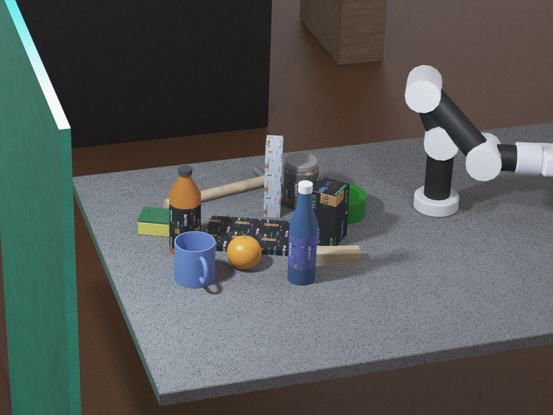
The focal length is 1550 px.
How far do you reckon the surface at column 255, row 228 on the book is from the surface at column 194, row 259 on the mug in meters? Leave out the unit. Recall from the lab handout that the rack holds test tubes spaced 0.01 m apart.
0.27
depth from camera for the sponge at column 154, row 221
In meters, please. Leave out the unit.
3.45
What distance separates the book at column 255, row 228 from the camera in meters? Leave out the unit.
3.48
